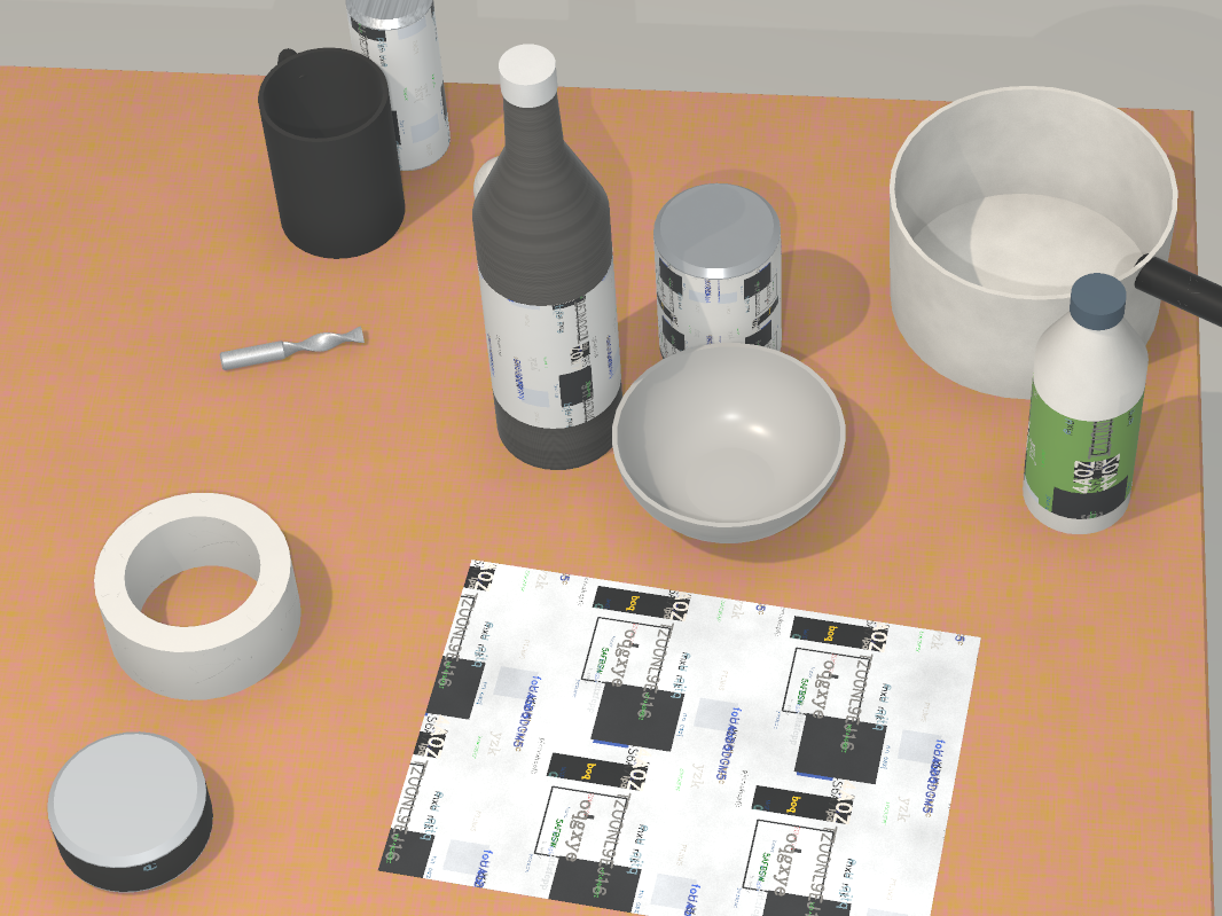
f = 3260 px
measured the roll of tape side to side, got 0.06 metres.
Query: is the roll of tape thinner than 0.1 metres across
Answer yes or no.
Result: yes
